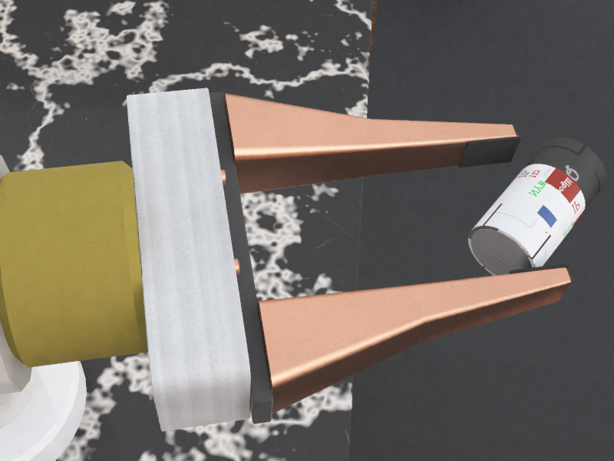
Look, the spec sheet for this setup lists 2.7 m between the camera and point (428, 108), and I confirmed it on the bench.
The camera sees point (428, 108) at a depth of 2.7 m.
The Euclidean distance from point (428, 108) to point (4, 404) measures 2.13 m.
